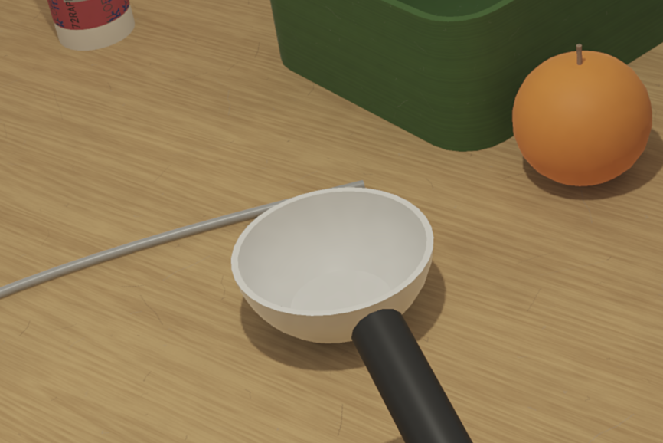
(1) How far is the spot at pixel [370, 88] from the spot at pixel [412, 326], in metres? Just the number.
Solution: 0.182
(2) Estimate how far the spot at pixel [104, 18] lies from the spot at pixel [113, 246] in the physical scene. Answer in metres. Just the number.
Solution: 0.215
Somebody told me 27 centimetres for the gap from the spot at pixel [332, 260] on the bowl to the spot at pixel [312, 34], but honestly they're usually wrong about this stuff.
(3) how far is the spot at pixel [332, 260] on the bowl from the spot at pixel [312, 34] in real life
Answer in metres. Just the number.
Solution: 0.175
